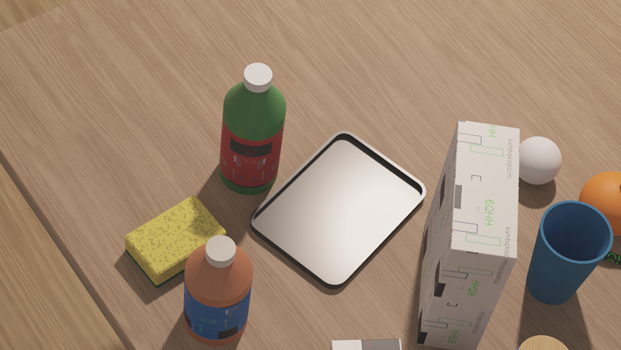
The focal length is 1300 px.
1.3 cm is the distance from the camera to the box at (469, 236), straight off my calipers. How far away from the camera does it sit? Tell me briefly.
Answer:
Roughly 1.26 meters. The 1.3 cm figure must have the wrong number or unit.
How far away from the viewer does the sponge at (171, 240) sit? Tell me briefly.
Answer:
About 1.42 meters.
